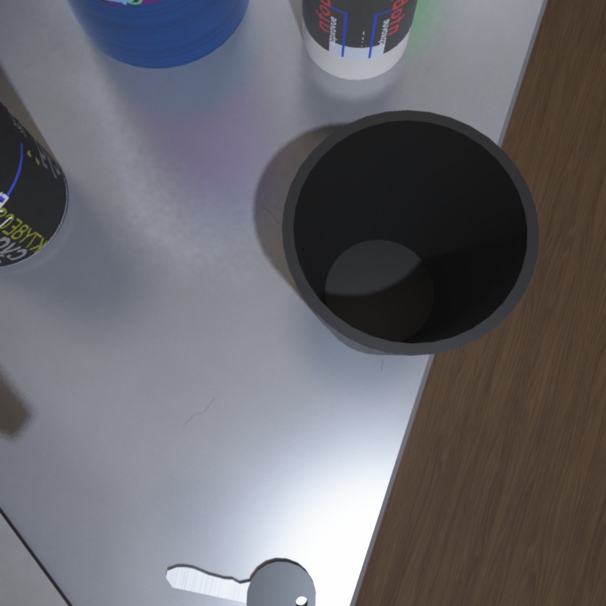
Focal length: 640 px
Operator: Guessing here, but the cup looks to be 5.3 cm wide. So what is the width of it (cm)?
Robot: 6.6 cm
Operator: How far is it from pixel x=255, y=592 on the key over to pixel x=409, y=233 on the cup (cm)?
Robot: 13.7 cm
